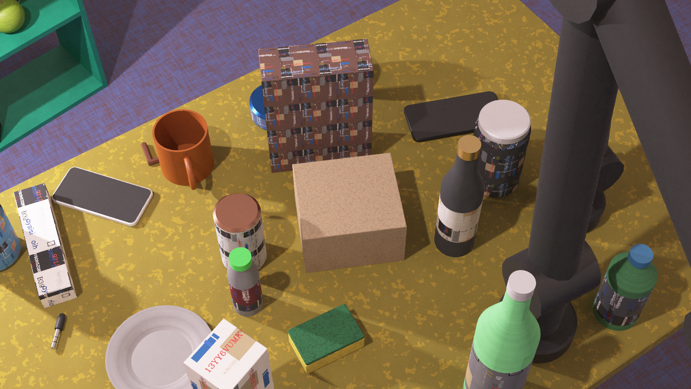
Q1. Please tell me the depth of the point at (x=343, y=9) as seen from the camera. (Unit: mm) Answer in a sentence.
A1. In camera coordinates, the point at (x=343, y=9) has a depth of 2670 mm.

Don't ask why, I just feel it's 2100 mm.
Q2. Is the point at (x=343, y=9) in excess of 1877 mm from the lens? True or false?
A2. true

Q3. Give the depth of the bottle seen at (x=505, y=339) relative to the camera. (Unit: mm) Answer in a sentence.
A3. The distance between the lens and the bottle seen at (x=505, y=339) is 1126 mm.

